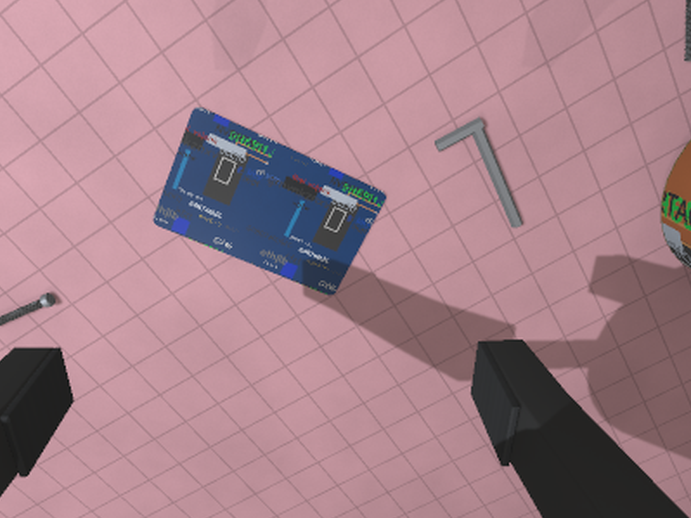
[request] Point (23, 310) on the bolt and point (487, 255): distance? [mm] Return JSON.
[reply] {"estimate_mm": 209}
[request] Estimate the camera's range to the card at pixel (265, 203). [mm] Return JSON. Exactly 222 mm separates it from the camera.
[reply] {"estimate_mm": 222}
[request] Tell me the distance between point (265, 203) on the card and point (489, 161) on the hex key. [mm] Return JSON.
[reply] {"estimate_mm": 93}
